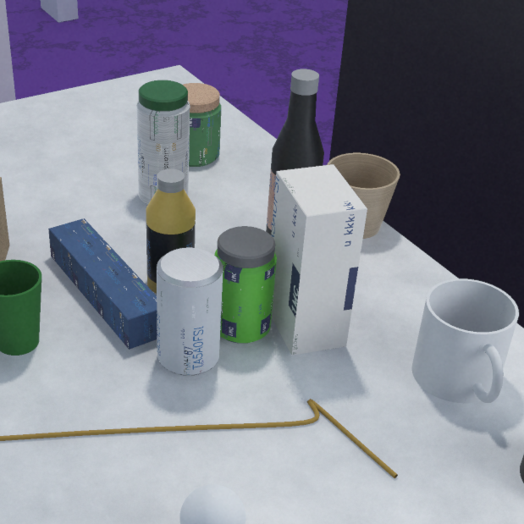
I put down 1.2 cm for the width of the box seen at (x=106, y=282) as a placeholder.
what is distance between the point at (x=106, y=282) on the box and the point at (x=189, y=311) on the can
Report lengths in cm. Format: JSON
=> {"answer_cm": 15.1}
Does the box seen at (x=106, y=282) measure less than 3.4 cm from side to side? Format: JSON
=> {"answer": false}
